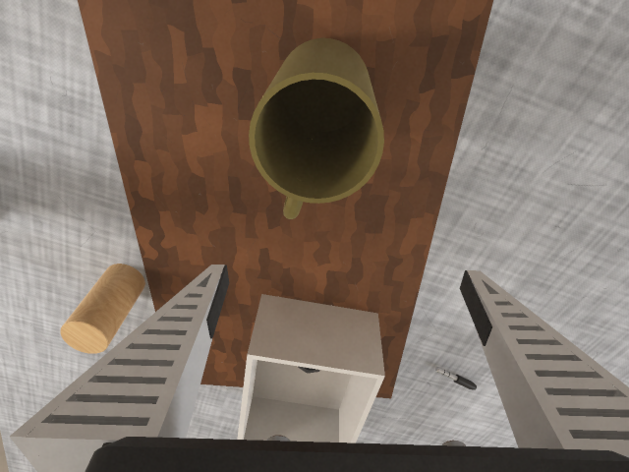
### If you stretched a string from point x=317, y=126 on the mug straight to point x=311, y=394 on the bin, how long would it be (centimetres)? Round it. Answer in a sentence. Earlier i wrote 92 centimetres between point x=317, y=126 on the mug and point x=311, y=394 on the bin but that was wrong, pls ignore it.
The distance is about 35 centimetres.

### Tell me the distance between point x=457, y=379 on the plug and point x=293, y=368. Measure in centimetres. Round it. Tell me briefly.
approx 19 centimetres

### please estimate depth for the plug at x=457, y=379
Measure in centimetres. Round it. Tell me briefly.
Looks like 47 centimetres.

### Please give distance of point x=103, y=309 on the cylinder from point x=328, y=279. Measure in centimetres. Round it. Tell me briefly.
Estimated: 21 centimetres.

